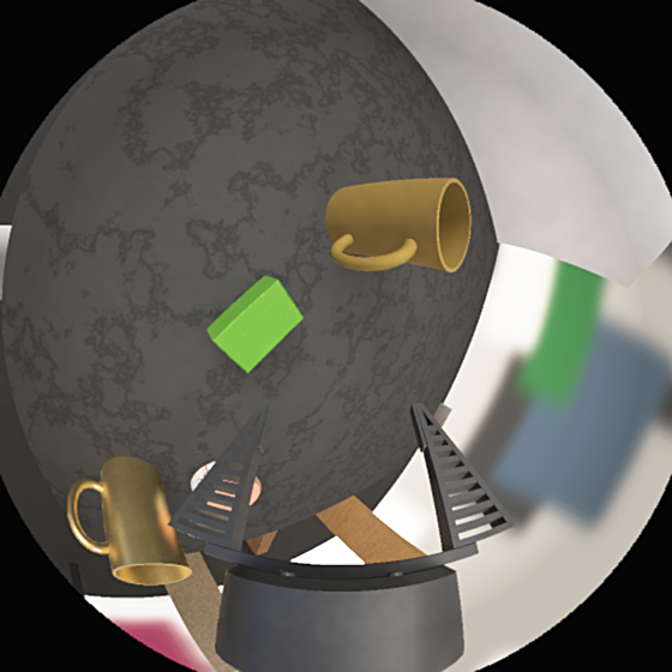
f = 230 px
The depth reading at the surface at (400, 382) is 17 in.
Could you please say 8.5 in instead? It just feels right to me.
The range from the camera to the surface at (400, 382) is 17 in.
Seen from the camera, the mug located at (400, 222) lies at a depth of 5.5 in.
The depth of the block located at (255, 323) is 6.3 in.
